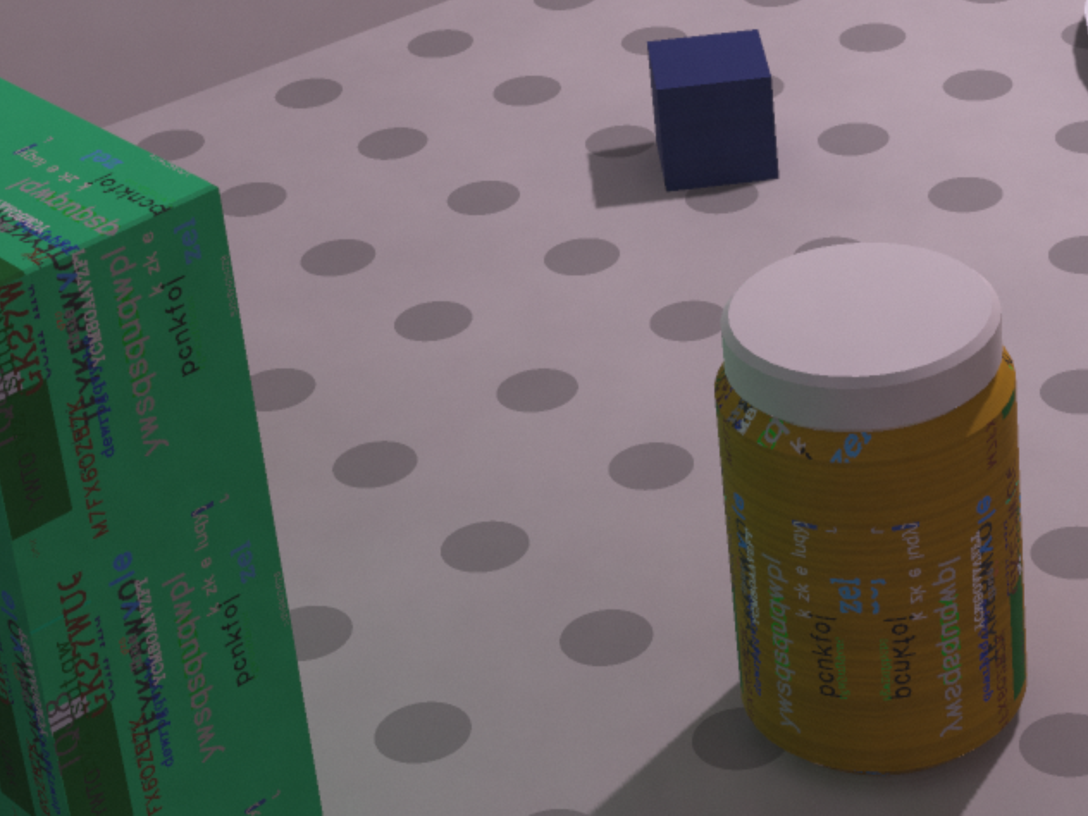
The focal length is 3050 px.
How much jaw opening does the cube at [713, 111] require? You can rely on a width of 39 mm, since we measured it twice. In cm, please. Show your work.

Real size ≈ 3.9 cm (from the question)
So the width is 3.9 cm.
